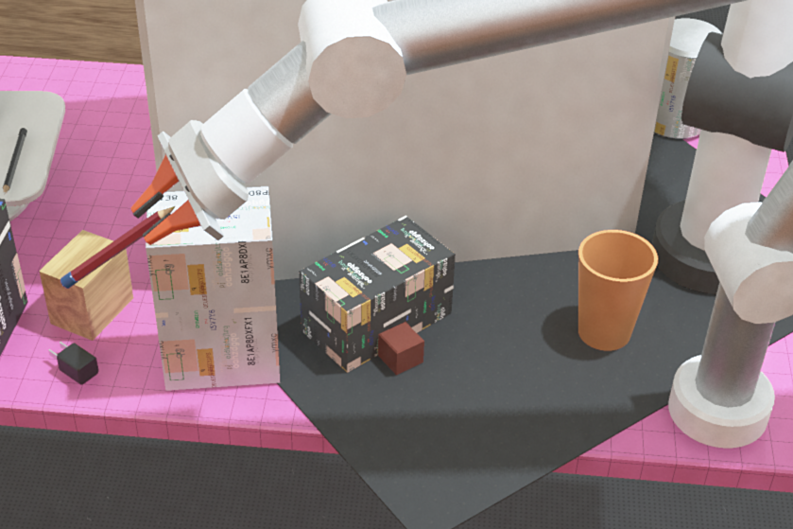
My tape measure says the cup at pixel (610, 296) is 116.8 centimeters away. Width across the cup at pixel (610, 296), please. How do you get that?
Distance = 116.8 cm (your figure)
Edges: (578, 290), (646, 290)
Span in the image = 646 - 578 = 68 px
Focal length ≈ 1340 px
True span = distance · span in the image / focal length = 116.8 · 68 / 1340 = 5.9 cm
